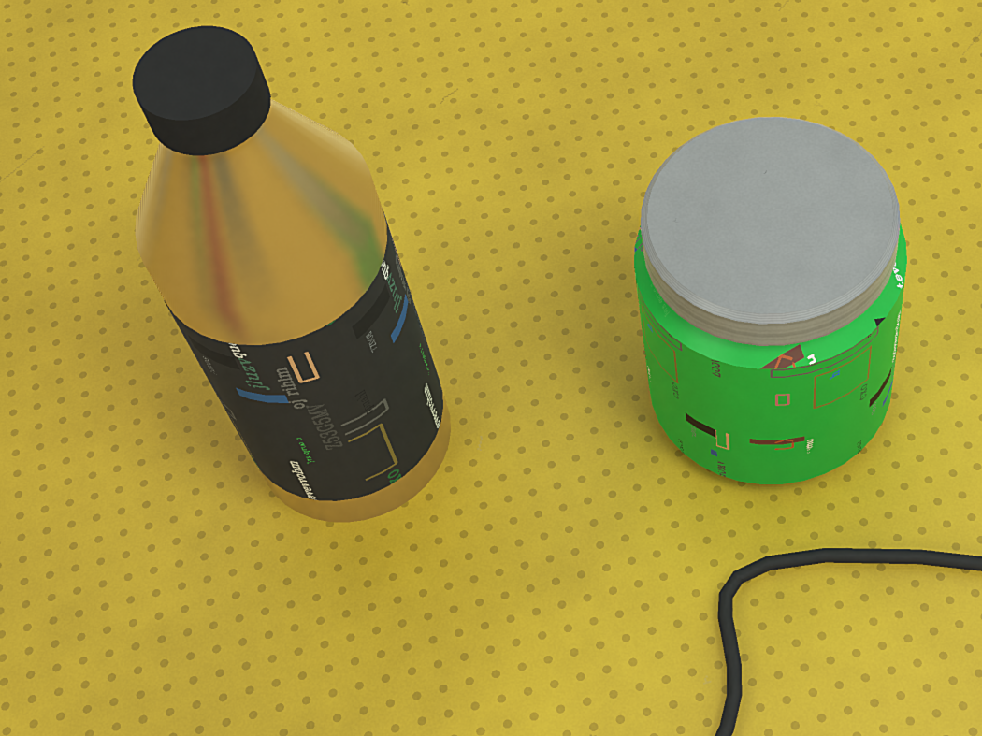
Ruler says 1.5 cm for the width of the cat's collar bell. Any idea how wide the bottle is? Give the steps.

Distance from the camera ≈ 43.9 cm
Edges: (179, 327), (384, 215)
Apparent size = √((384 − 179)² + (327 − 215)²) = 234 px
Focal length ≈ 1640 px
Actual size = distance from the camera × apparent size ÷ focal length = 43.9 × 234 ÷ 1640 = 6.3 cm
